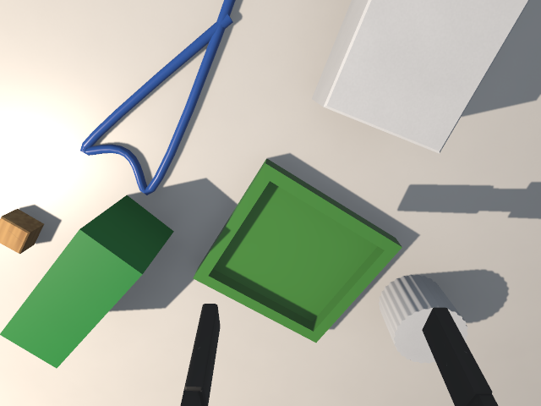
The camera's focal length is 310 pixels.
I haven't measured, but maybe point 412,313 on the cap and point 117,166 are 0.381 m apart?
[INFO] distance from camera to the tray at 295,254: 0.199 m.
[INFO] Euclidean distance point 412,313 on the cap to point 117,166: 0.191 m.
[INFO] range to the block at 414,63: 0.109 m.
